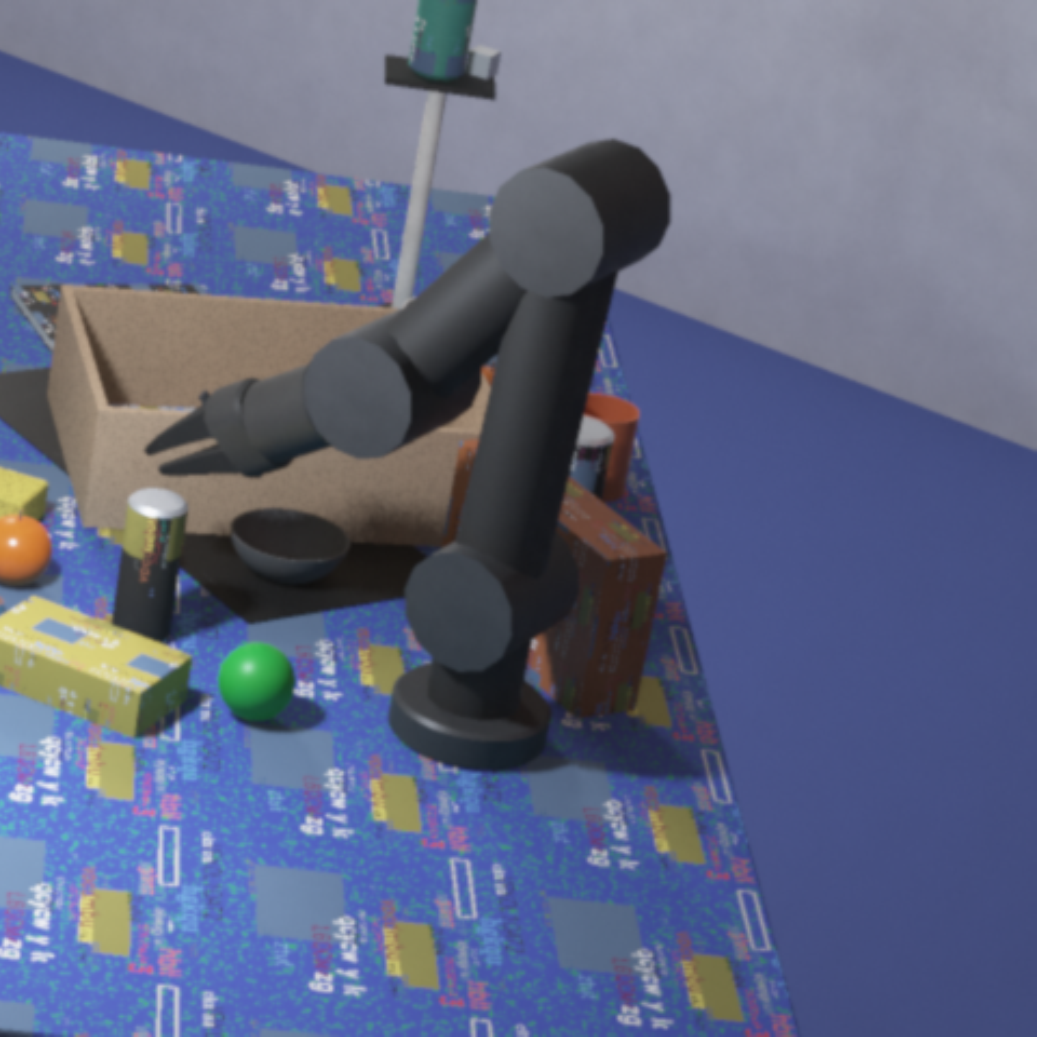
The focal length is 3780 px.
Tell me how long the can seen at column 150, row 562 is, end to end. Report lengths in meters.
0.13

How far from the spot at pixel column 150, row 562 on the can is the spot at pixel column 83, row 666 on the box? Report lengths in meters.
0.15

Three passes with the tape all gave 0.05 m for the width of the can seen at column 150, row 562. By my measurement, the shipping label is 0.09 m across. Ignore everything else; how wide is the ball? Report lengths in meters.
0.06

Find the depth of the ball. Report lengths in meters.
3.14

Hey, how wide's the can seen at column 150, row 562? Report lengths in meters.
0.05

